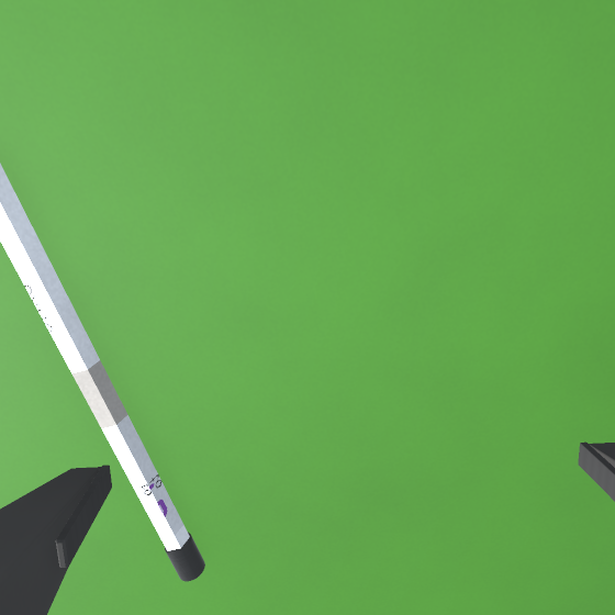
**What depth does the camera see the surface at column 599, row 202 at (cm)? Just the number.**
11

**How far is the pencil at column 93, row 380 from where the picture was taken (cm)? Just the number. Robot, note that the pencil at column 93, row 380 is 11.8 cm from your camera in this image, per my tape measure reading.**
11.8

